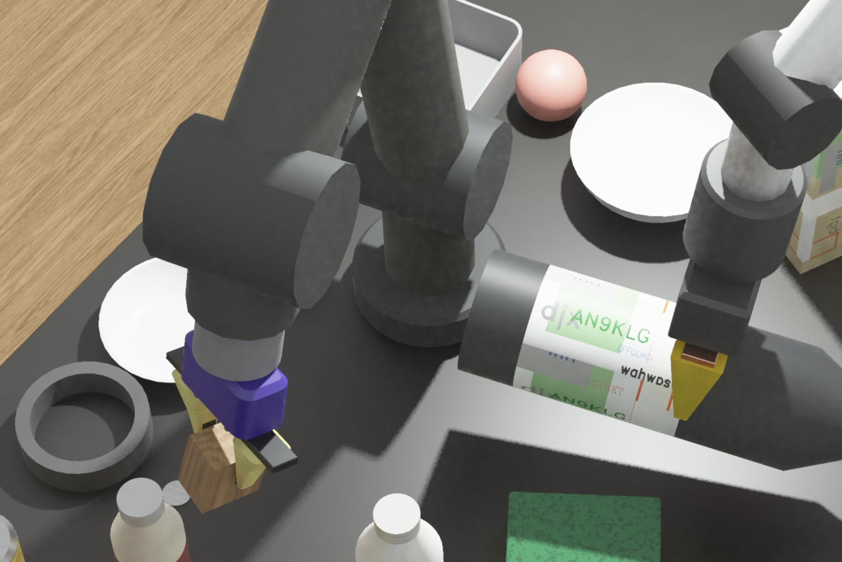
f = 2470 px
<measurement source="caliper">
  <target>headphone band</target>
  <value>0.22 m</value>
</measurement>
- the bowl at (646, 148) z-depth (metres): 1.95
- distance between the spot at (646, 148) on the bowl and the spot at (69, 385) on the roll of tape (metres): 0.49
